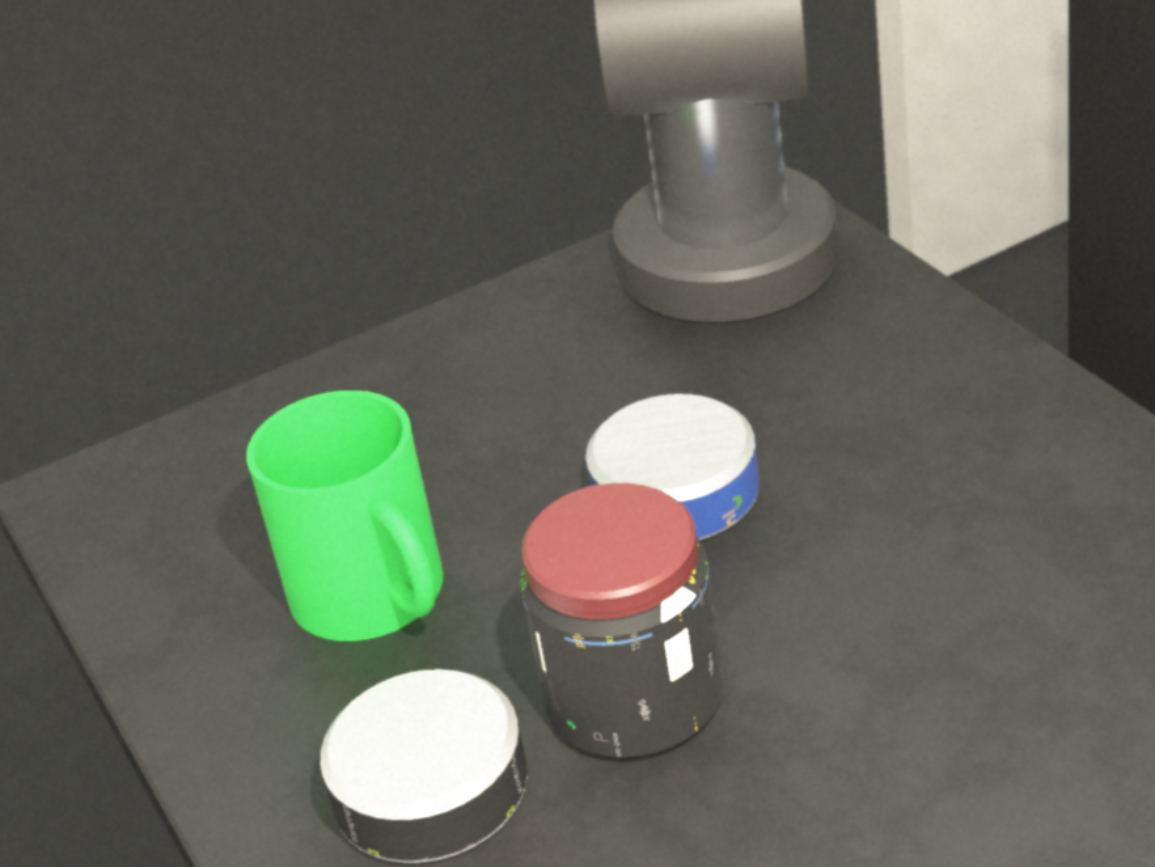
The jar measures 79 mm across.
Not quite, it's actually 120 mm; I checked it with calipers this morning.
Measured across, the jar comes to 120 mm.
